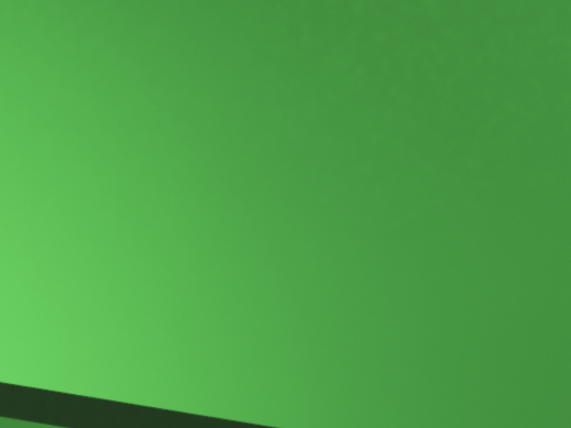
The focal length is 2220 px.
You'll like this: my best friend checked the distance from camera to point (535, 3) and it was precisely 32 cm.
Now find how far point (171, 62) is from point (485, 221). 5.1 cm
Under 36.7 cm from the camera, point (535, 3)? Yep
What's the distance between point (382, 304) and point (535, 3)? 5.3 cm
